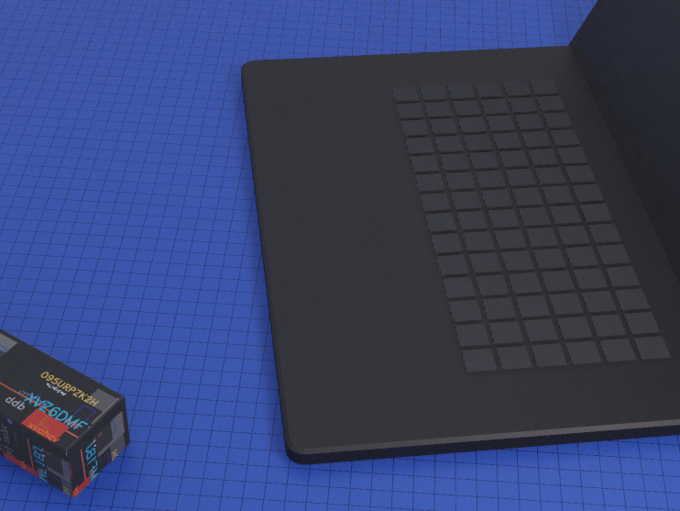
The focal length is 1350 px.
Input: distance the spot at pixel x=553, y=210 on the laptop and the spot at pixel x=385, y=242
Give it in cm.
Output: Approximately 10.6 centimeters.
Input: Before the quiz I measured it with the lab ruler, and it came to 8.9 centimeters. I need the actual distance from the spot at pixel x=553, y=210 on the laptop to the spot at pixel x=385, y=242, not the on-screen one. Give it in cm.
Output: 8.9 centimeters.
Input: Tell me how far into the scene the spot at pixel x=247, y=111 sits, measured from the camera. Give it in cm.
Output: Approximately 73.7 centimeters.
